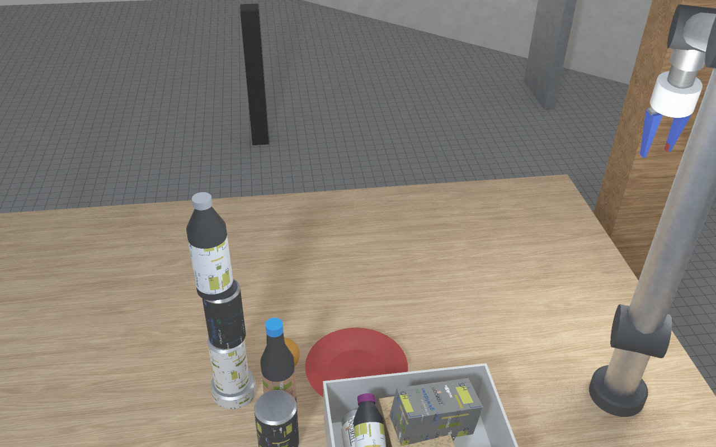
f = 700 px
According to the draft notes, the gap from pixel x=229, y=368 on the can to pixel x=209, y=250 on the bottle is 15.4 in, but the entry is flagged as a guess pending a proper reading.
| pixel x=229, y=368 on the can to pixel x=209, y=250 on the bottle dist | 10.9 in. |
